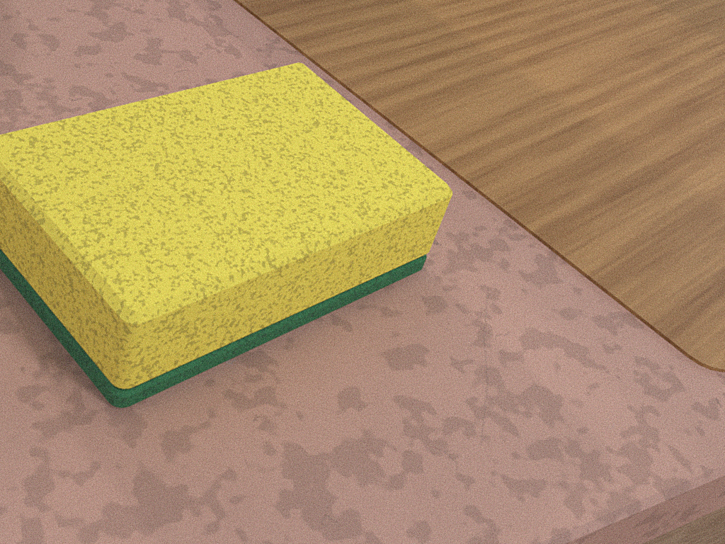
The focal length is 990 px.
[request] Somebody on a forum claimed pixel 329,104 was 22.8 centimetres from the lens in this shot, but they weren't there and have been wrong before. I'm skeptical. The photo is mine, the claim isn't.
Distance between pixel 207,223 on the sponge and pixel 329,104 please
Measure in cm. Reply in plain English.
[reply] Around 7.1 centimetres.
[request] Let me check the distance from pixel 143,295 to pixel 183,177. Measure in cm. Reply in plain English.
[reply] Roughly 4.5 centimetres in a straight line.
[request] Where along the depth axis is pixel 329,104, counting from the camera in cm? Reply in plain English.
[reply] Depth: 29.5 centimetres.
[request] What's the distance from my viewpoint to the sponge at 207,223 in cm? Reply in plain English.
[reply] It's 24.2 centimetres away.
